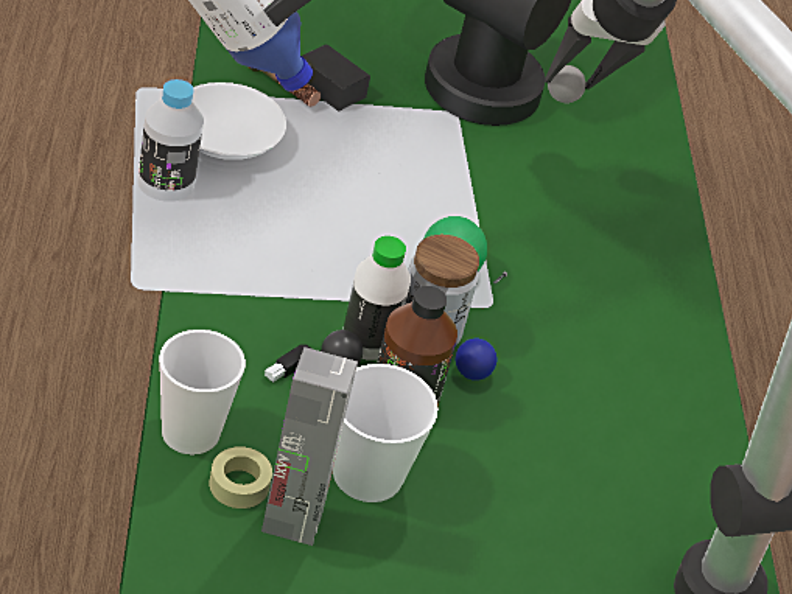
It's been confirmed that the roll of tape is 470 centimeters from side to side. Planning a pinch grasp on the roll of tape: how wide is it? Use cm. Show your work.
470 centimeters can't be right, so I'll go by the picture.
Depth ≈ 158.6 cm
Edges: (210, 477), (271, 477)
Size in the image = 271 − 210 = 61 px
Focal length ≈ 1830 px
Actual size = depth × size in the image ÷ focal length = 158.6 × 61 ÷ 1830 = 5.3 cm
